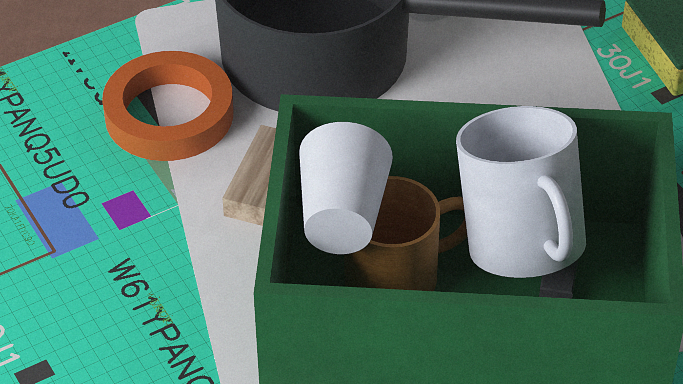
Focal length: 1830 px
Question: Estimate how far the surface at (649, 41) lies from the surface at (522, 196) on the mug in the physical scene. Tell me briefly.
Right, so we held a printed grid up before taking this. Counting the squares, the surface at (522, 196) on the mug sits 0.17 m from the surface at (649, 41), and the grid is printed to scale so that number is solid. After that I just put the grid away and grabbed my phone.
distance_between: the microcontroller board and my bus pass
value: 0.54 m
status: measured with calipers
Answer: Straight line: 0.17 m.

